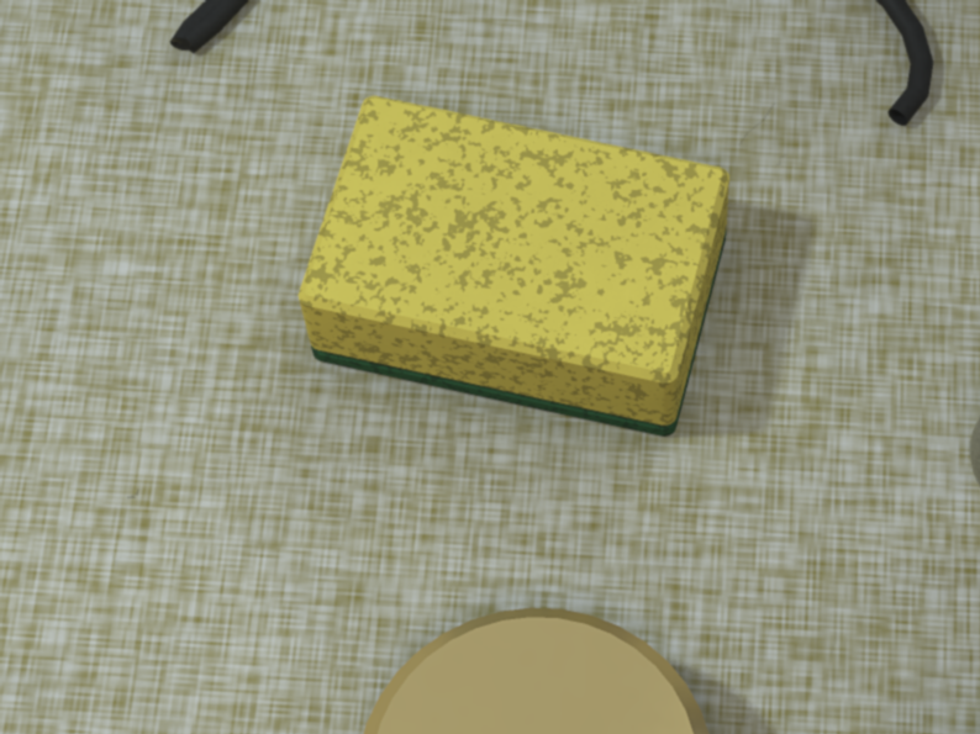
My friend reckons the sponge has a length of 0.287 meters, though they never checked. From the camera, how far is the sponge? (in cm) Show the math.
True span ≈ 10.2 cm
Edges: (322, 220), (708, 305)
Span in pixels = √((708 - 322)² + (305 - 220)²) = 395 px
Focal length ≈ 2580 px
Depth = focal length × true span / span in pixels = 2580 × 10.2 / 395 = 66.6 cm
